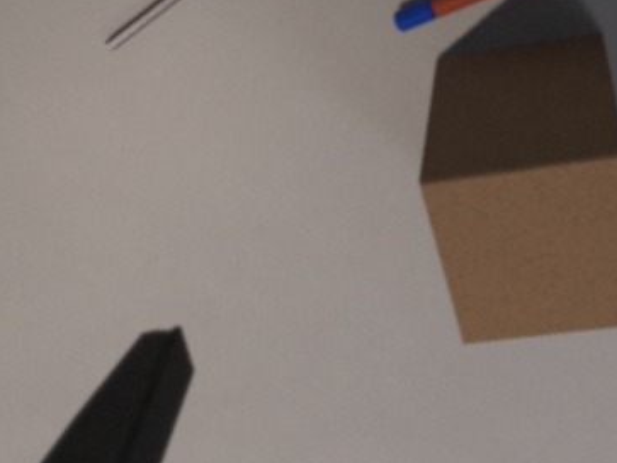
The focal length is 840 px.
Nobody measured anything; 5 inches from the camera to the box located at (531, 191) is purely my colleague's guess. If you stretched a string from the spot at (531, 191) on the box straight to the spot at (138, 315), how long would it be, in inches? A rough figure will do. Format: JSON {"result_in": 9}
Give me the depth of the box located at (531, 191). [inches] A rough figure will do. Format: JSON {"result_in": 9}
